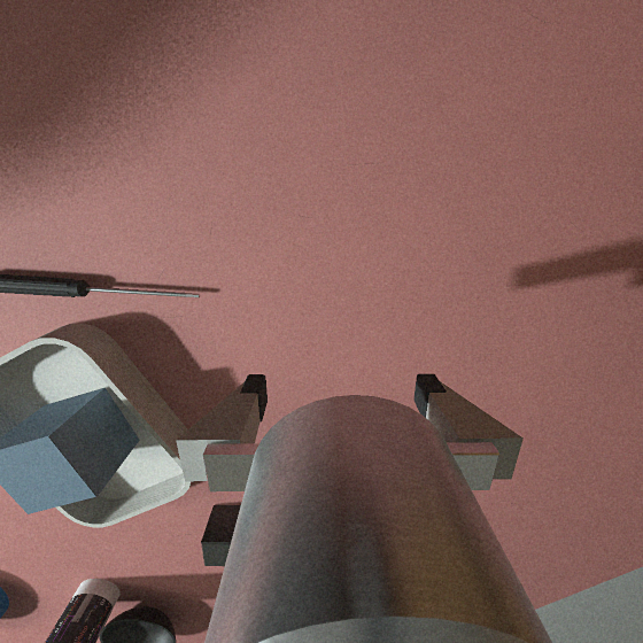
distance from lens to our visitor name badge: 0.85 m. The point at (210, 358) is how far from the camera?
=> The point at (210, 358) is at a depth of 0.26 m.
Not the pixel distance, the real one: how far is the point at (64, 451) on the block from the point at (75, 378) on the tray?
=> The vector from the point at (64, 451) on the block to the point at (75, 378) on the tray has a length of 0.069 m.
